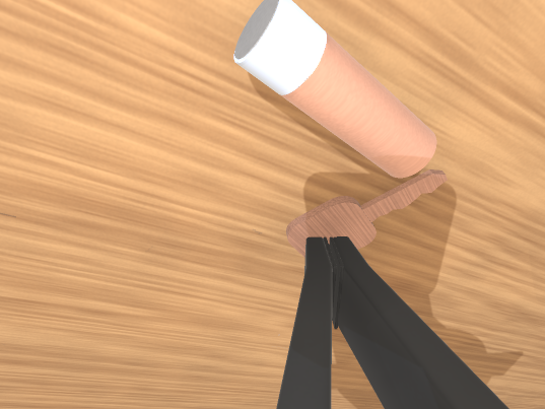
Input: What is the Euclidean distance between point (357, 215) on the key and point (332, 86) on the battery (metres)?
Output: 0.053m.
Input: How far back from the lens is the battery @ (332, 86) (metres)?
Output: 0.067m.
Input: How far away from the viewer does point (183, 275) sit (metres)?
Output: 0.124m.
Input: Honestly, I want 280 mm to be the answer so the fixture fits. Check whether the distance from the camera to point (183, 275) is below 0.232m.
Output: Yes.
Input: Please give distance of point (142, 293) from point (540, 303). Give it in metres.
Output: 0.193m.
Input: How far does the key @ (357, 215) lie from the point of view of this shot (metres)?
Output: 0.11m.
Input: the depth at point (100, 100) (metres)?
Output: 0.077m.
